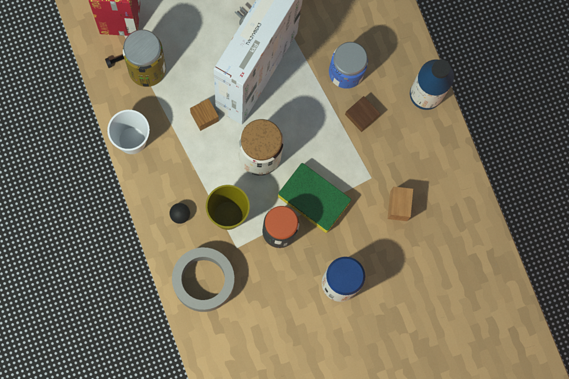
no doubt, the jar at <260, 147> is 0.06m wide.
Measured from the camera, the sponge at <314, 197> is 1.82m away.
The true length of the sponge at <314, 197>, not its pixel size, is 0.09m.
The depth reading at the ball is 1.82m.
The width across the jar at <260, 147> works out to 0.06m.
